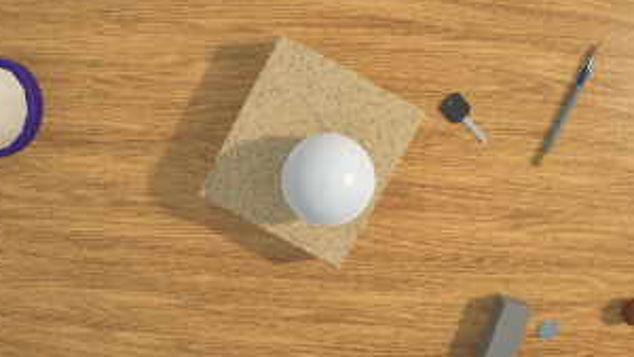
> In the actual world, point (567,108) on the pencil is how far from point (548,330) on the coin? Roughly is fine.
8 inches.
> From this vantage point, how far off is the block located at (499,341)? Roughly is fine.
21 inches.
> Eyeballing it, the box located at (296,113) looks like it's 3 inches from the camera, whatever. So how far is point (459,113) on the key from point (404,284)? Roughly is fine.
6 inches.
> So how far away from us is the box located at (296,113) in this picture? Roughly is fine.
19 inches.
